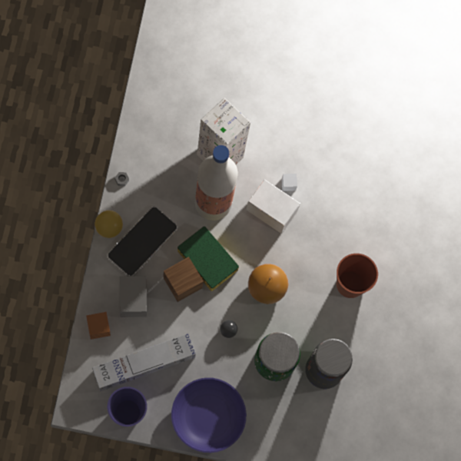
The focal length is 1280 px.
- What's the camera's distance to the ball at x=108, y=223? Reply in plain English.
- The depth of the ball at x=108, y=223 is 8.4 ft.
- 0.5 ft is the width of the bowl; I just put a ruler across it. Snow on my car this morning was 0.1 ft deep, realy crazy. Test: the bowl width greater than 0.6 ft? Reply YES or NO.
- NO.
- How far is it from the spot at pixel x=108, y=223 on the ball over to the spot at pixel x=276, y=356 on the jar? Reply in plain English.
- Going straight from the spot at pixel x=108, y=223 on the ball to the spot at pixel x=276, y=356 on the jar covers 1.5 ft.
